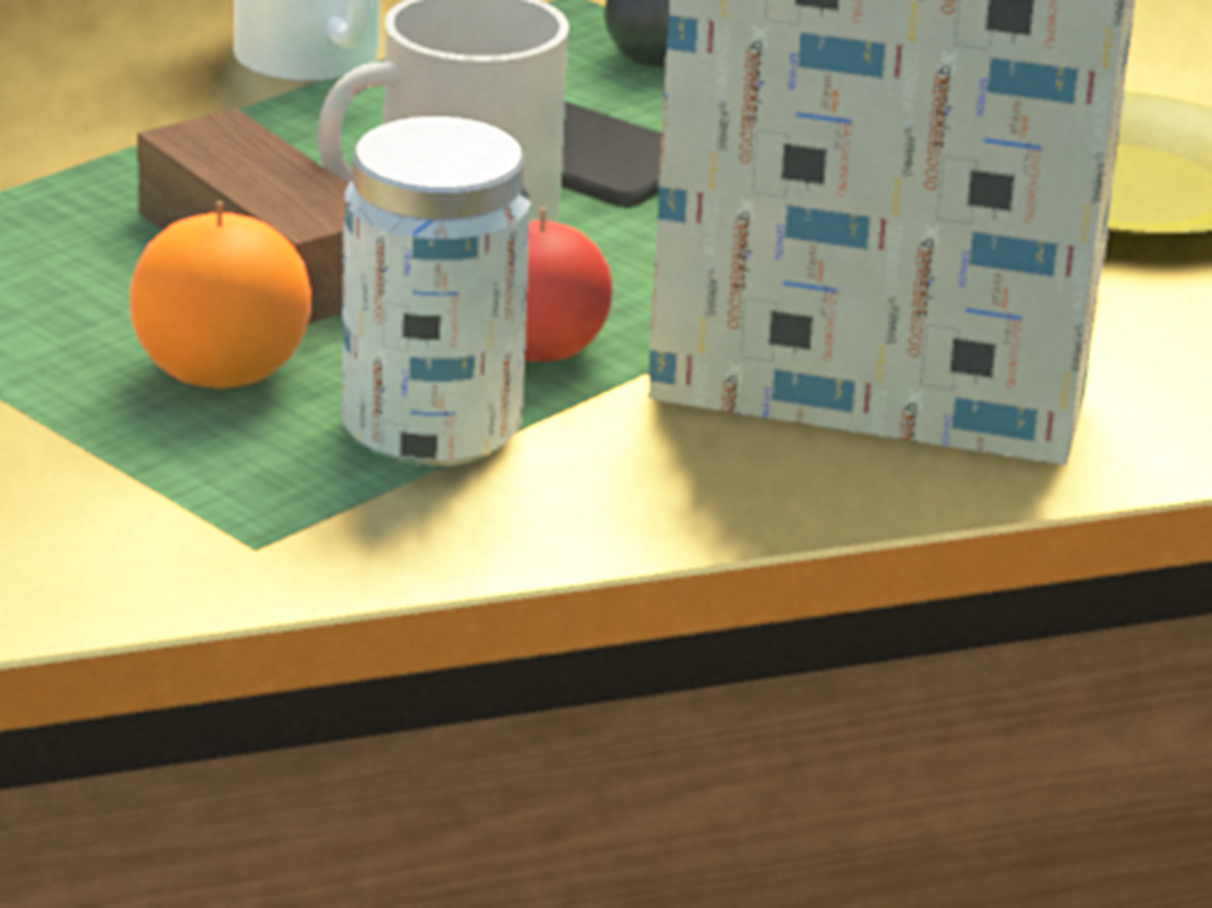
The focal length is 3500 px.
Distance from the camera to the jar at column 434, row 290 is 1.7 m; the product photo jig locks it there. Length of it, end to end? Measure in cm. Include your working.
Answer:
Depth = 170.0 cm (as stated)
Edges: (429, 464), (440, 119)
Size in the image = sqrt((440 - 429)^2 + (464 - 119)^2) = 345 px
Real size = depth * size in the image / focal length = 170.0 * 345 / 3500 = 16.8 cm
